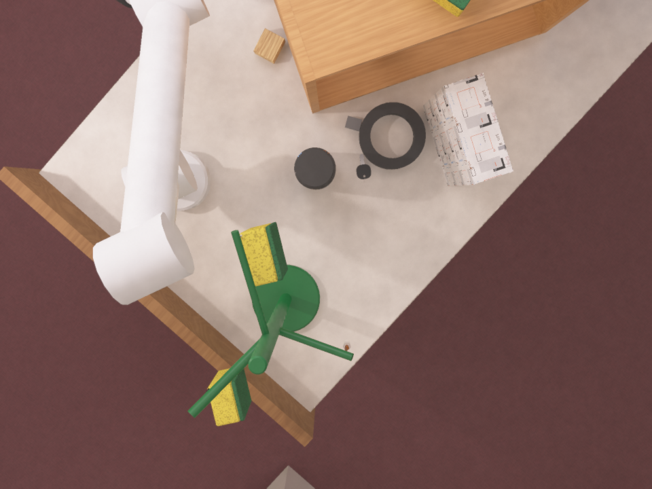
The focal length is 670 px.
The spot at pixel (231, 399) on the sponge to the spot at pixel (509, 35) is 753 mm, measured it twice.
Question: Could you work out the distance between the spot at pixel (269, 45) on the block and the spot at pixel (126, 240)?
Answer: Approx. 523 mm.

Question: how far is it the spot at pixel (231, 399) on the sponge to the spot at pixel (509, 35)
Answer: 753 mm.

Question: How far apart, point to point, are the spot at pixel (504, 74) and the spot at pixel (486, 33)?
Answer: Approx. 76 mm.

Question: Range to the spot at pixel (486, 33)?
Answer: Approx. 1140 mm.

